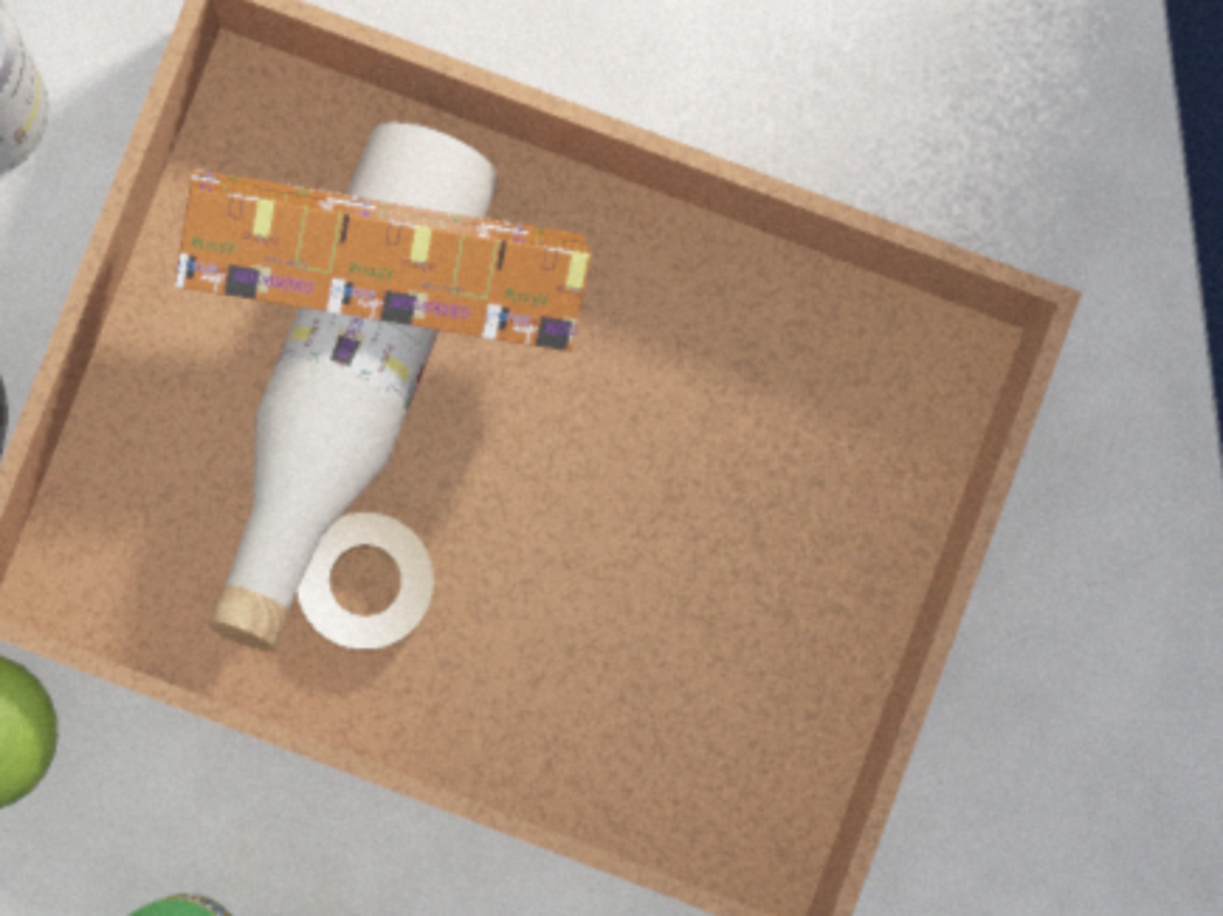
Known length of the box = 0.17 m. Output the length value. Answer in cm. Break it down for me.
Actual size: about 17.0 cm (your figure)
No estimate is needed, so the answer is 17.0 cm.
